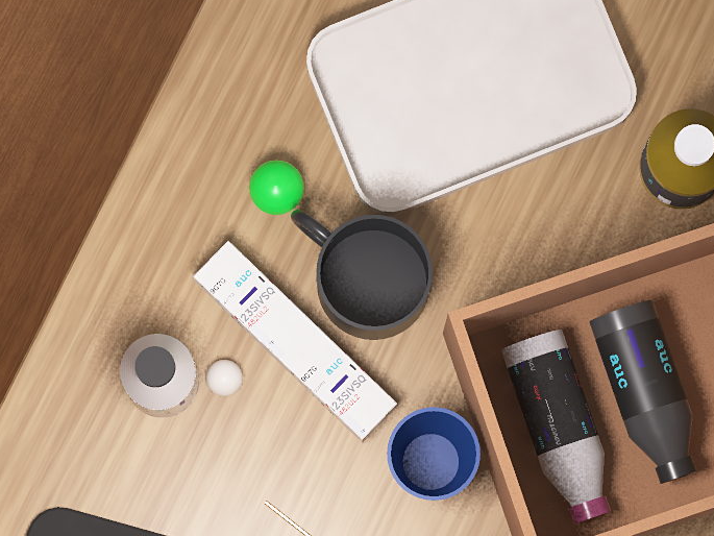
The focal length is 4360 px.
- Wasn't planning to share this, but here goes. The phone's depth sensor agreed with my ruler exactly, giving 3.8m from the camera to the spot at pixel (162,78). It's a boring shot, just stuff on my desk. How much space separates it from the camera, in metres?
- 3.8m
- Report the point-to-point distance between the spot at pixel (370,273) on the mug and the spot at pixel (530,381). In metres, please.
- 0.15m
